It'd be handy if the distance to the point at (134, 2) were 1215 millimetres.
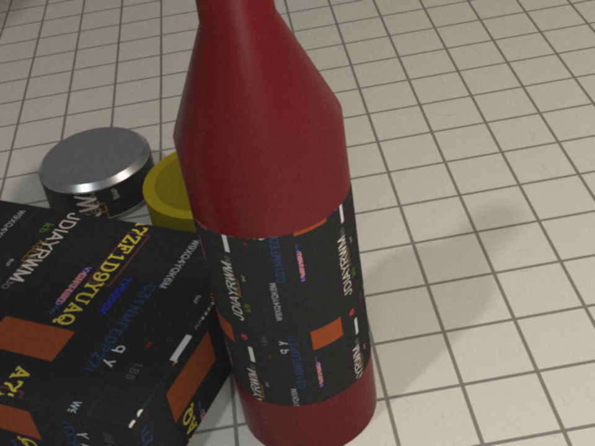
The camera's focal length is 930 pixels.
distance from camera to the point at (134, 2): 997 millimetres
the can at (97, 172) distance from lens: 677 millimetres
